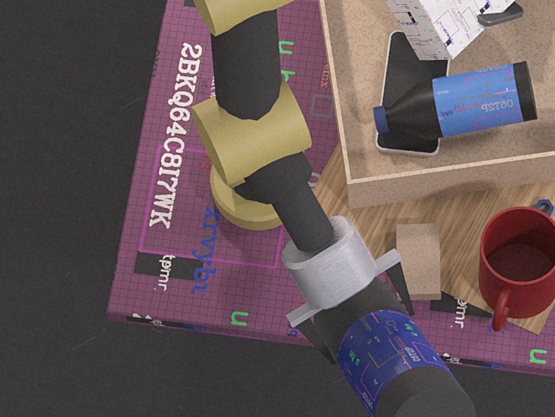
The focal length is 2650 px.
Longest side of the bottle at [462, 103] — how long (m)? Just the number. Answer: 0.18
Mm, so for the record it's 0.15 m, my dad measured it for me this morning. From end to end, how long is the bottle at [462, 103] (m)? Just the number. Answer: 0.15
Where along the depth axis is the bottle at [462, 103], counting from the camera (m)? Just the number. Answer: 2.45
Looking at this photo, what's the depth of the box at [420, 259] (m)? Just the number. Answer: 2.44
